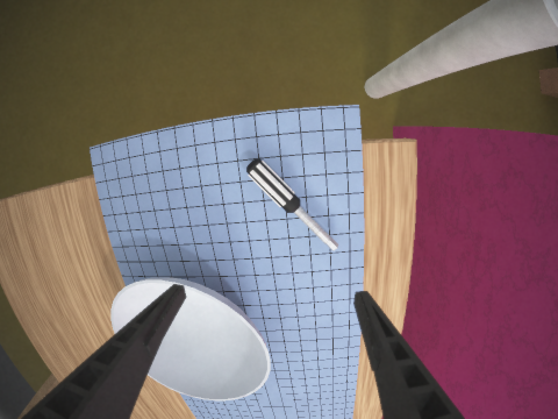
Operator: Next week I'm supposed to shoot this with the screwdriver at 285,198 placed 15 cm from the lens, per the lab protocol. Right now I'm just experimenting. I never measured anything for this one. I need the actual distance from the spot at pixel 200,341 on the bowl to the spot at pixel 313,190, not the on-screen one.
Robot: 20.9 cm
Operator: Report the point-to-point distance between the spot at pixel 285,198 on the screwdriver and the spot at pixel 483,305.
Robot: 55.3 cm
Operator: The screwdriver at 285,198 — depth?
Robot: 20.1 cm
